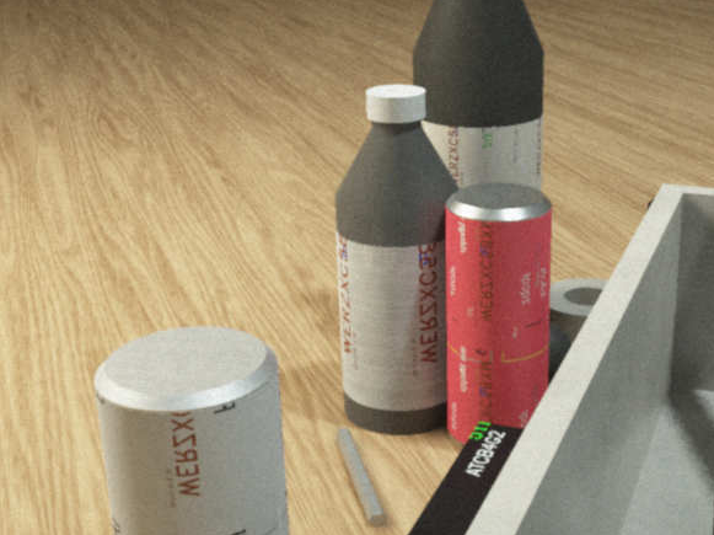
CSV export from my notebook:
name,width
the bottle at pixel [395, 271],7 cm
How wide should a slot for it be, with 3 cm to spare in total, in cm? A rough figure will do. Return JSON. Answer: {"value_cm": 10}
